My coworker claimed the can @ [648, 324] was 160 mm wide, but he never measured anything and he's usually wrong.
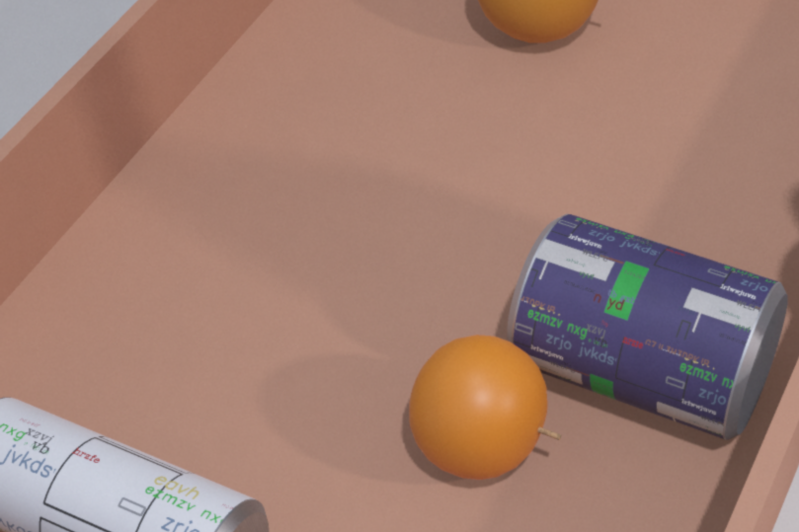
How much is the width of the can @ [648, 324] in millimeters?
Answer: 71
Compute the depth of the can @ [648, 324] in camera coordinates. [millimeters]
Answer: 626
